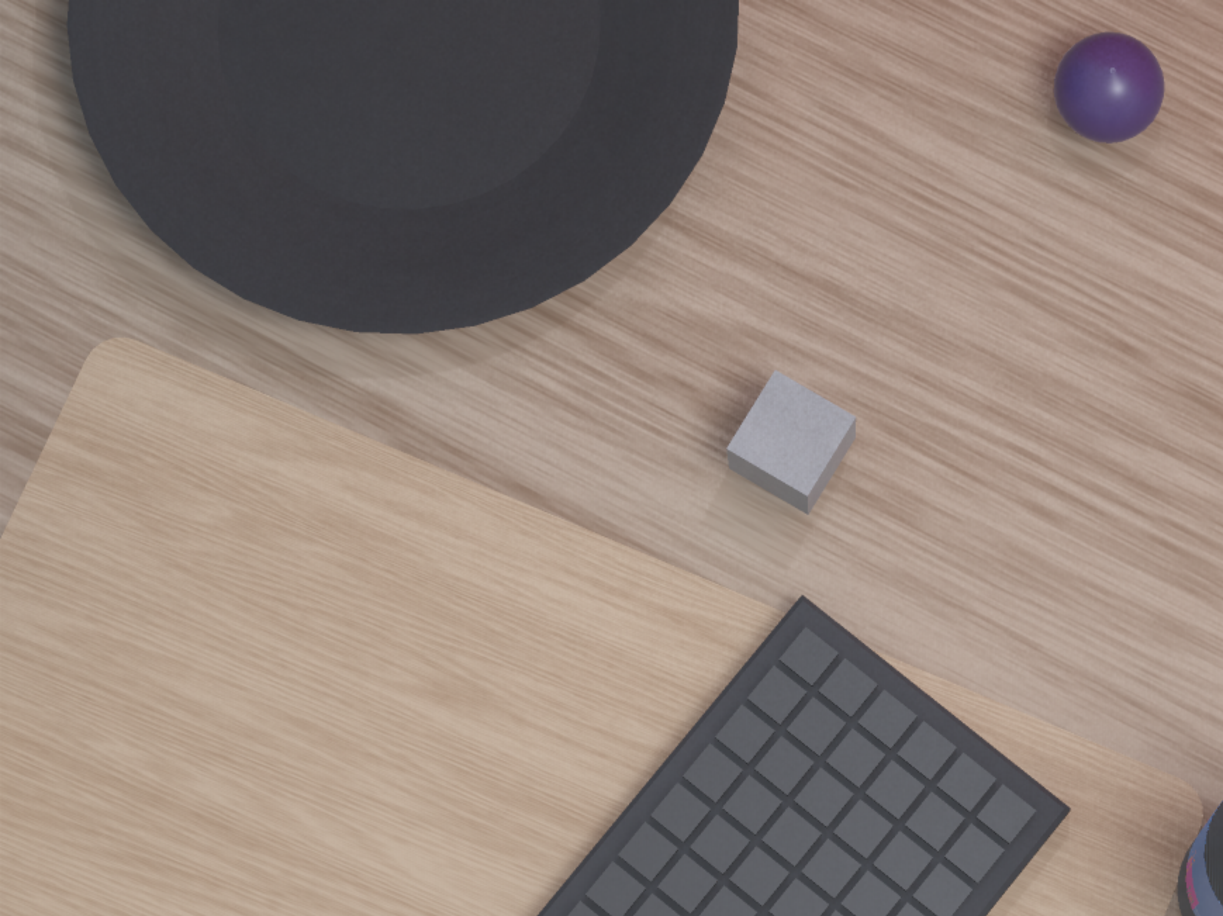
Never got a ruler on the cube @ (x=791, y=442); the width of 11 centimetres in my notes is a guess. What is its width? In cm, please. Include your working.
Distance from the camera ≈ 150.1 cm
Edge pixels: (747, 416), (835, 468)
Span in the image = √((835 − 747)² + (468 − 416)²) = 102 px
Focal length ≈ 4000 px
Actual span = distance from the camera × span in the image ÷ focal length = 150.1 × 102 ÷ 4000 = 3.8 cm
